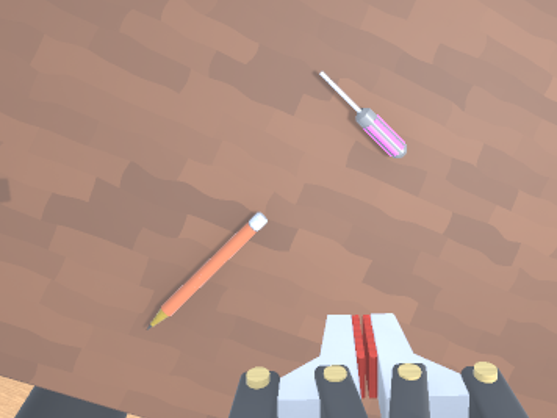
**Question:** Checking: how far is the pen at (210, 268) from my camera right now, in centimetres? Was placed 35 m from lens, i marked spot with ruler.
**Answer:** I think there's been a mix-up: it looks like 35cm, not 35 m.

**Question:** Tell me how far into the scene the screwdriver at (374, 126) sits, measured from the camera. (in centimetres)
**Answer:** 33.1cm

